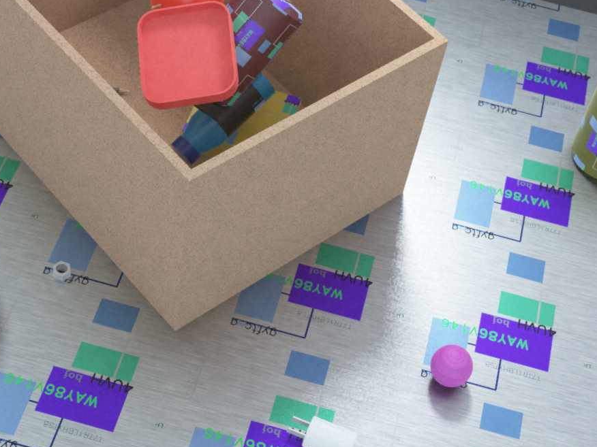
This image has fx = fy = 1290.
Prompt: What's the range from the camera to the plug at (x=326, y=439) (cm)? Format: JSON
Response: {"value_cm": 113.2}

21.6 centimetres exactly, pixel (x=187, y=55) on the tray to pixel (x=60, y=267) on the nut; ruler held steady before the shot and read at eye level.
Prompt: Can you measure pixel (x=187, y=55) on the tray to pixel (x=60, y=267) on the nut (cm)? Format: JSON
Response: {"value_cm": 21.6}

